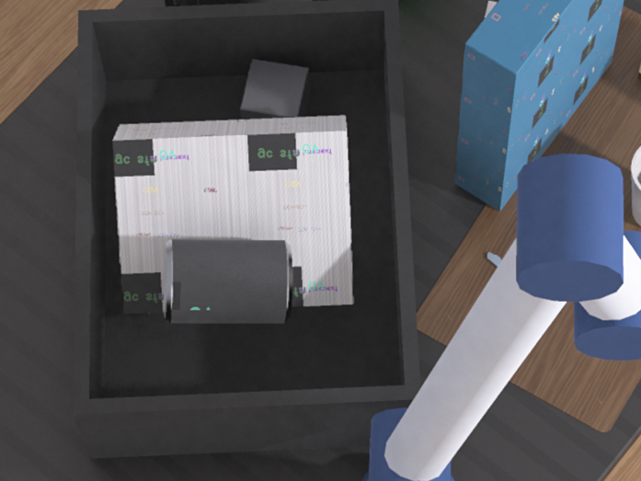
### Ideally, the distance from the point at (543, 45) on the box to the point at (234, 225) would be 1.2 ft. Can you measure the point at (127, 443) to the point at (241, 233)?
0.7 ft

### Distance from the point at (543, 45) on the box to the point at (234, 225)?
1.1 ft

